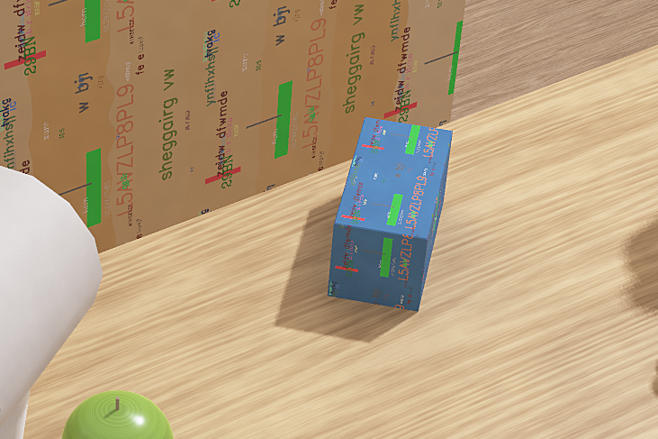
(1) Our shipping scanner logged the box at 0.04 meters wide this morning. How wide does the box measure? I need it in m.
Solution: 0.04
